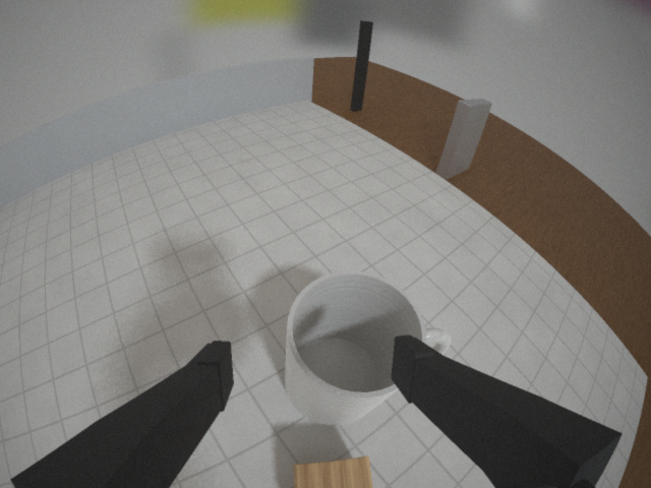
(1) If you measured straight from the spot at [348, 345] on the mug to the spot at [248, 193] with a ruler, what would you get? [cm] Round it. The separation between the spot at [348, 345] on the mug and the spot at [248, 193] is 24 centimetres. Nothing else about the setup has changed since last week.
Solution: 24
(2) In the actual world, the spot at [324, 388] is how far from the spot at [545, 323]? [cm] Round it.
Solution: 31
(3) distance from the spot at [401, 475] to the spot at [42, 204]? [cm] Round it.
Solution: 60
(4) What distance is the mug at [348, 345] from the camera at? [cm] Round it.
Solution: 25
